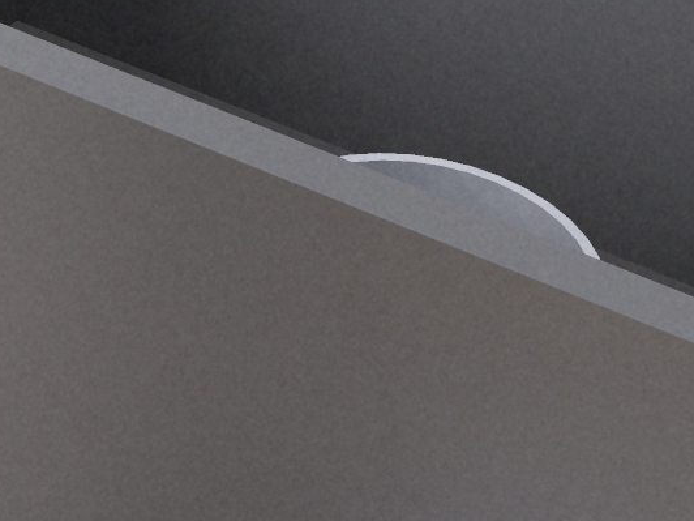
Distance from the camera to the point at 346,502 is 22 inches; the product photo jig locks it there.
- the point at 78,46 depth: 37.7 inches
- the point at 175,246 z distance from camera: 21.3 inches
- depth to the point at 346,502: 22 inches
